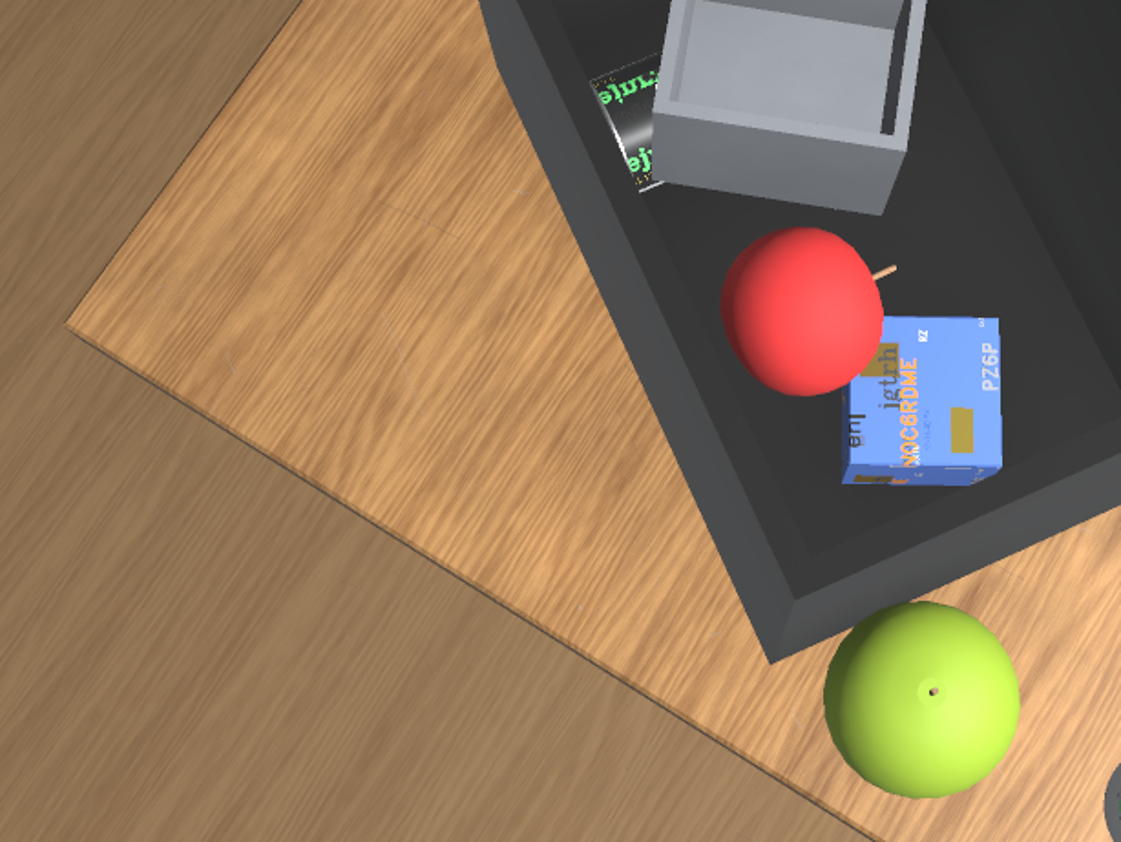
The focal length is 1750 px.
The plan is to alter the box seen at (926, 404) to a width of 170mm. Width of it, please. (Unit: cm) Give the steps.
Depth ≈ 72.2 cm
Opposite edges: (842, 400), (999, 400)
Span in pixels = 999 - 842 = 157 px
Real span = depth × span in pixels / focal length = 72.2 × 157 / 1750 = 6.5 cm
